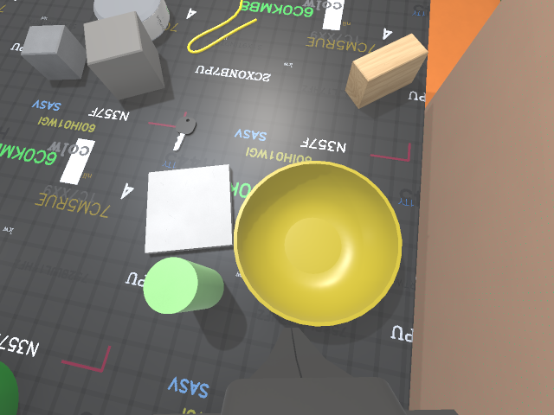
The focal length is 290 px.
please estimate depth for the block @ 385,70 about 291 millimeters
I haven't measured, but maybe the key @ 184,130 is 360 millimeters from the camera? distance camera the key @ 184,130 about 332 millimeters
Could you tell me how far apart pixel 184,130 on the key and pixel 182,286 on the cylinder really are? about 198 millimeters
